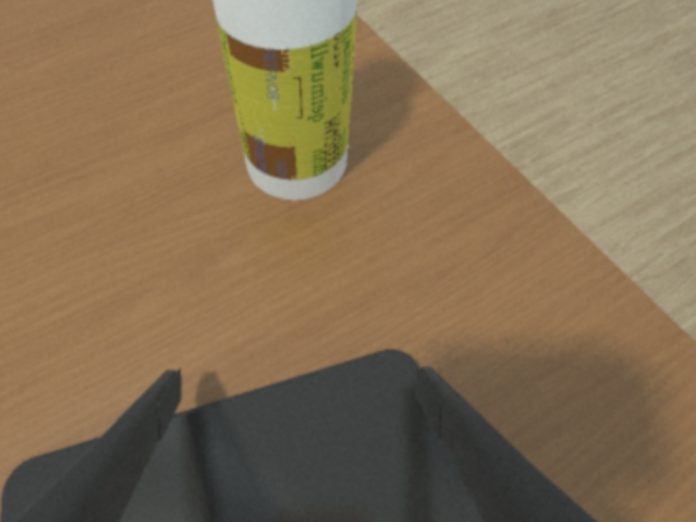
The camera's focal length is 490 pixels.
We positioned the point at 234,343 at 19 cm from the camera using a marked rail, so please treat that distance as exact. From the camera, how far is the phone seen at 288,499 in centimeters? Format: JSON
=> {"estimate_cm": 16}
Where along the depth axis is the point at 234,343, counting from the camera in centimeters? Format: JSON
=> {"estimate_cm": 19}
